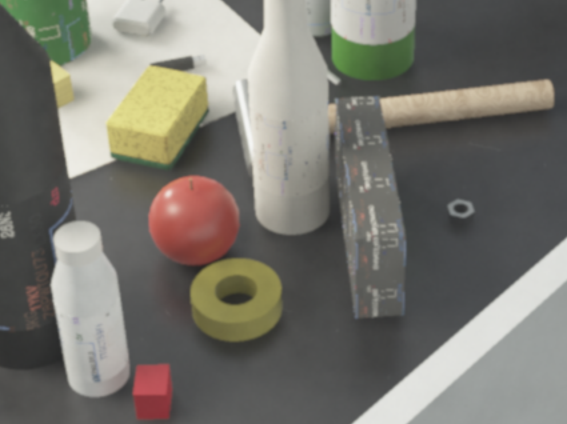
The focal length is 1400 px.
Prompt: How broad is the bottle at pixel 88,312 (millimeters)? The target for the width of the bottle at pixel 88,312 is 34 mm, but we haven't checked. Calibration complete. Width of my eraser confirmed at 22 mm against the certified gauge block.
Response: approx. 42 mm

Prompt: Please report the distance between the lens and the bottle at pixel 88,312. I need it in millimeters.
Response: approx. 934 mm

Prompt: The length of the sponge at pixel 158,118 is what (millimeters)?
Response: approx. 94 mm

